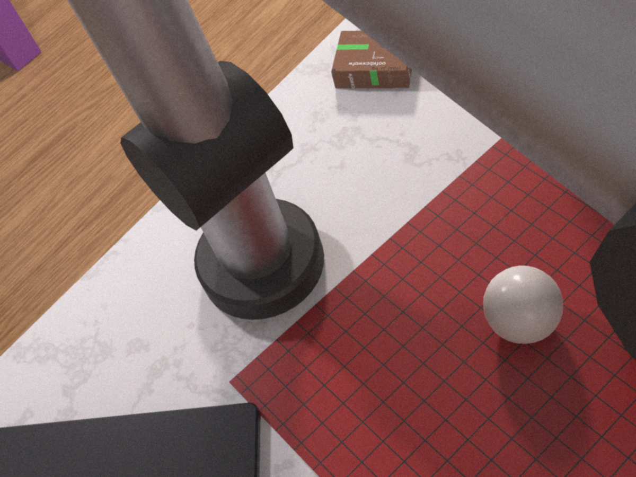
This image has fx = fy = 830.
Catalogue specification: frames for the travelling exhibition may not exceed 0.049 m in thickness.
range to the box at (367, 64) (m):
0.937
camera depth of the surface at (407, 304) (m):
0.784
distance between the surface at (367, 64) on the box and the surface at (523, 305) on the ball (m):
0.373
